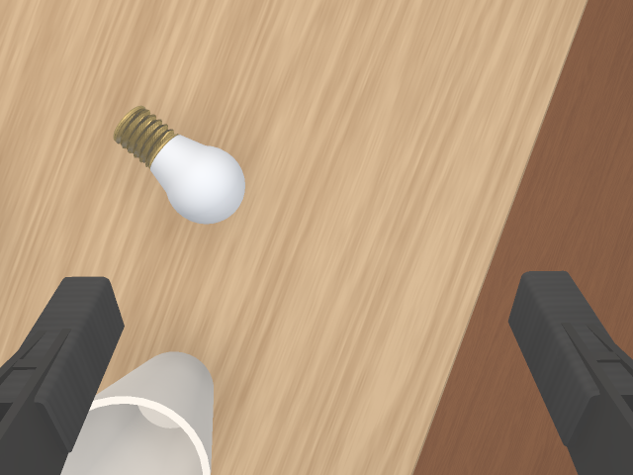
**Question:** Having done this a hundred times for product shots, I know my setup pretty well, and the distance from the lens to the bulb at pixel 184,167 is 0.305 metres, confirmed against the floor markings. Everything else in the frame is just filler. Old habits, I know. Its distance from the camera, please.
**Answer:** 0.305 metres

